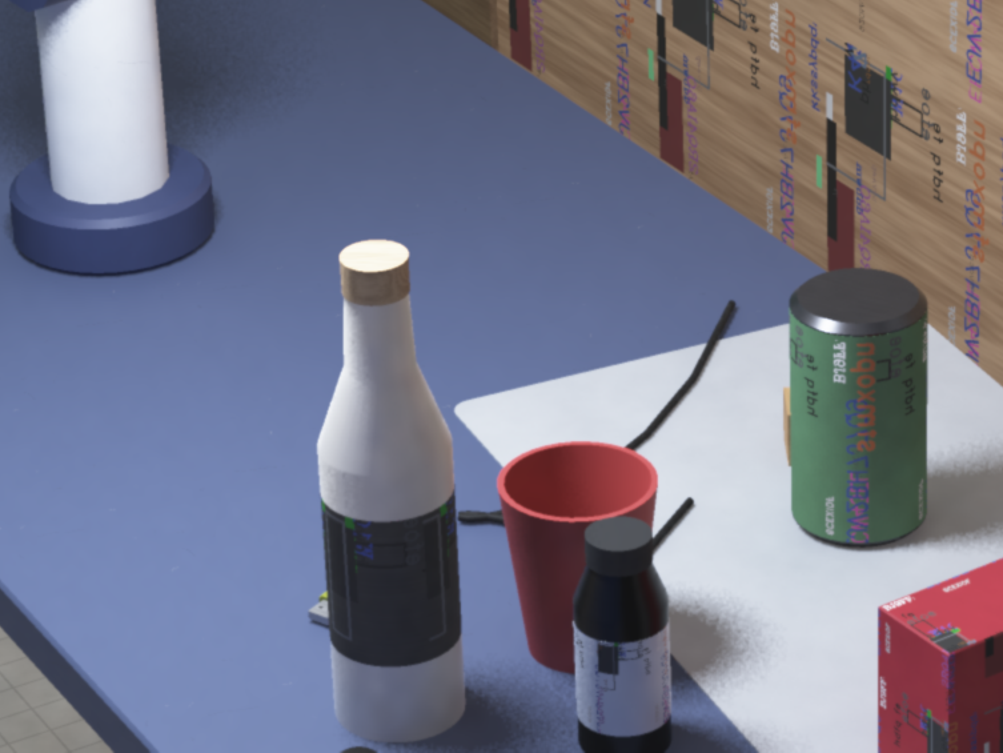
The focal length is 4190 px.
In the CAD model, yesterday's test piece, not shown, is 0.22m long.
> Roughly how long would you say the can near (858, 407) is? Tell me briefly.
Roughly 0.13m at its longest.
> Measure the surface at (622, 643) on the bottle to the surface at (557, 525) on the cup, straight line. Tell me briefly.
I get 0.07m.
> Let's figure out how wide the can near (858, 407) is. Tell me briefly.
0.06m, roughly.
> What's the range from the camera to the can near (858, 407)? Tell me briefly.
The camera is 1.99m from the can near (858, 407).
